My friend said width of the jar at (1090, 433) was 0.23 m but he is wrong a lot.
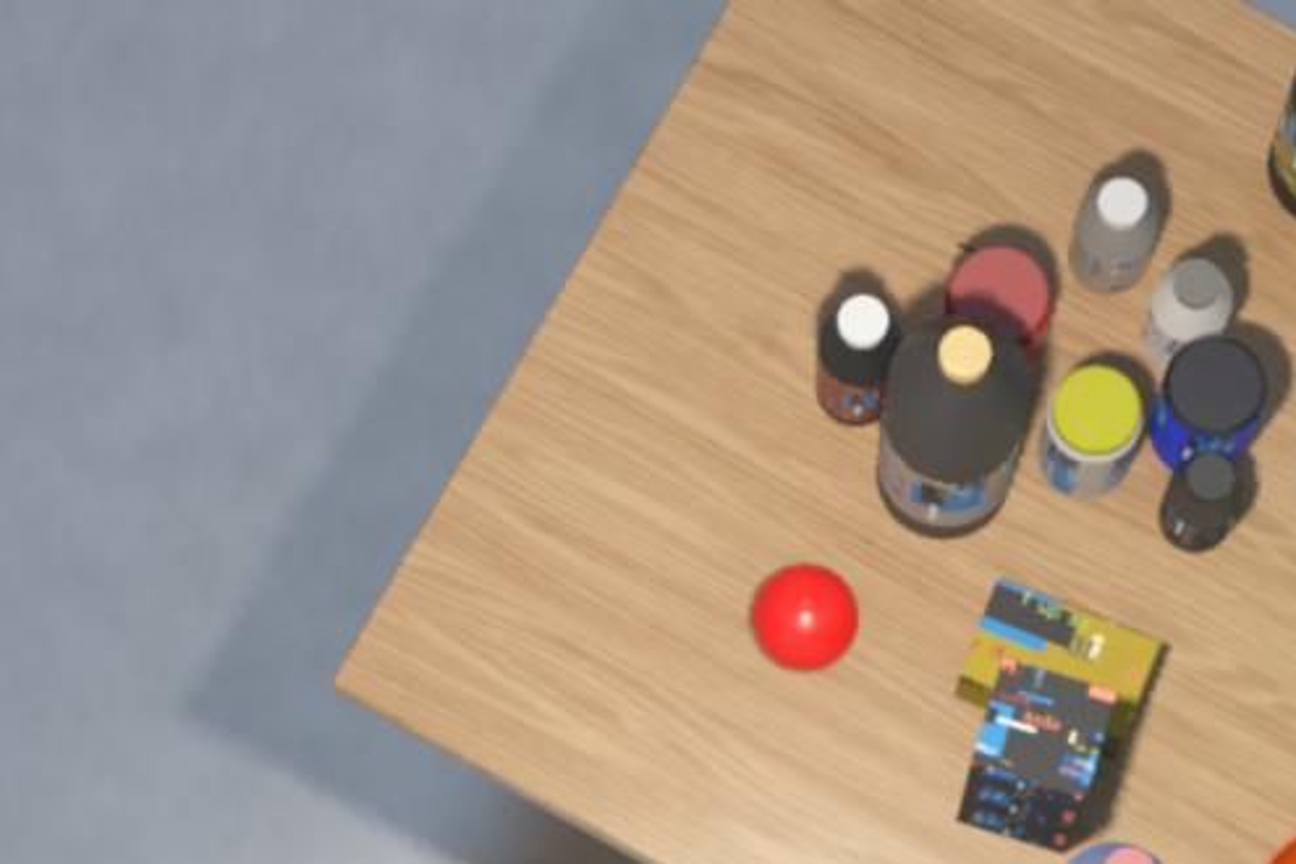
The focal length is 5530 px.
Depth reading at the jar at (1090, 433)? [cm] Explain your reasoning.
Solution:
Physical size ≈ 5.7 cm
Opposite edges: (1046, 421), (1135, 443)
Size in the image = √((1135 − 1046)² + (443 − 421)²) = 92 px
Depth = focal length × physical size ÷ size in the image = 5530 × 5.7 ÷ 92 = 342.6 cm
